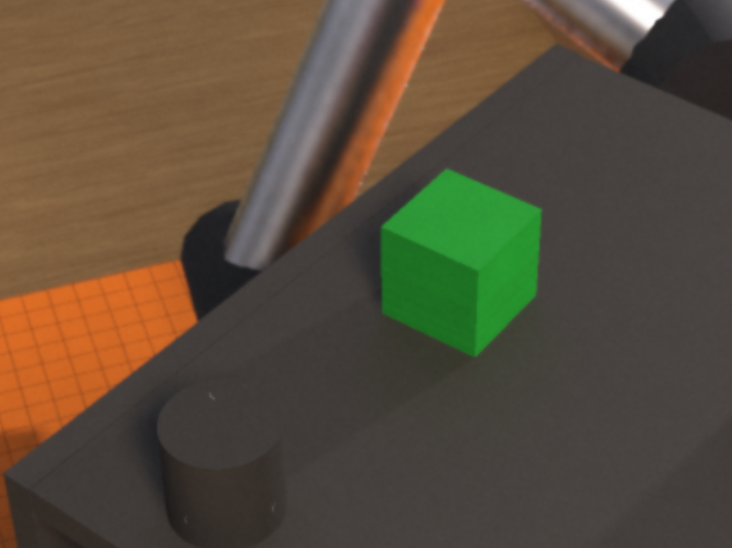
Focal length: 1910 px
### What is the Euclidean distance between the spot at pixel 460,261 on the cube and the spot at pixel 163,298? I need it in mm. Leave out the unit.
660

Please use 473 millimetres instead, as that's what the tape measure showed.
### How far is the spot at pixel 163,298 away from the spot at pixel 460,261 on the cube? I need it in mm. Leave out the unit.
473

